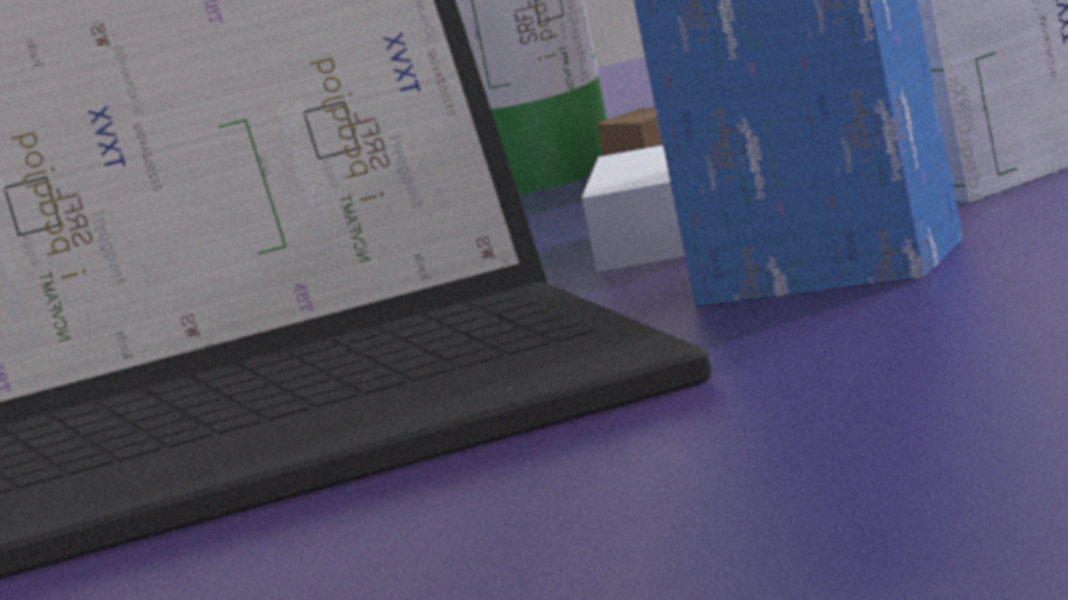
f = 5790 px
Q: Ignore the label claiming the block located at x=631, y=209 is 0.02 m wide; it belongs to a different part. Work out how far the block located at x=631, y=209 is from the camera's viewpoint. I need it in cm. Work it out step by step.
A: Real span ≈ 3.5 cm
Edge pixels: (587, 217), (672, 200)
Span in pixels = sqrt((672 - 587)^2 + (217 - 200)^2) = 87 px
Distance = focal length * real span / span in pixels = 5790 * 3.5 / 87 = 232.9 cm
